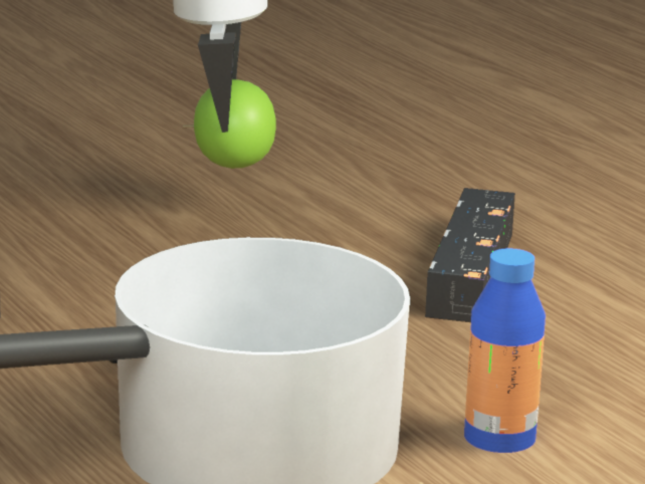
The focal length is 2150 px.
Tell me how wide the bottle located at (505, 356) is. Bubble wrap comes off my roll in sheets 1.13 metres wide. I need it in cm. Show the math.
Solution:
Distance from the camera ≈ 148.0 cm
Endpoints: (469, 348), (542, 353)
Size in pixels = √((542 − 469)² + (353 − 348)²) = 73 px
Physical size = distance from the camera × size in pixels ÷ focal length = 148.0 × 73 ÷ 2150 = 5.0 cm
